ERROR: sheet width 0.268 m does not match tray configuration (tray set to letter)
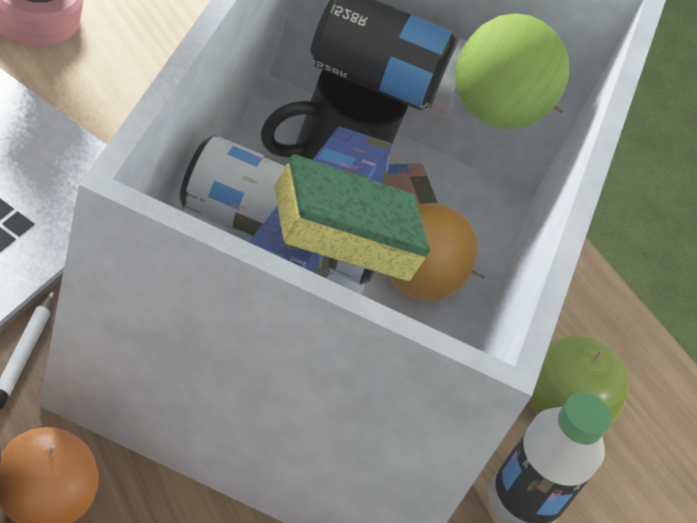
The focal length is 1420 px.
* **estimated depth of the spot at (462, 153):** 1.132 m.
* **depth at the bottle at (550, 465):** 0.883 m.
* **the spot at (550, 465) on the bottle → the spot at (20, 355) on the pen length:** 0.345 m.
